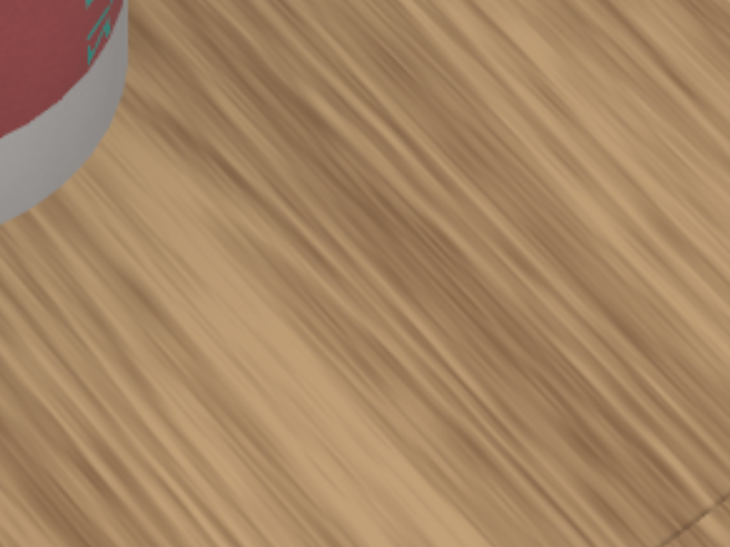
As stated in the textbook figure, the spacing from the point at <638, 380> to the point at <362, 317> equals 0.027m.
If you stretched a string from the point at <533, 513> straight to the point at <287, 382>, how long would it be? Approx. 0.026m
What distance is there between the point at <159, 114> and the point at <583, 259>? Approx. 0.044m
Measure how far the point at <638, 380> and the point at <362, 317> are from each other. 0.027m
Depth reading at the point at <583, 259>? Approx. 0.302m
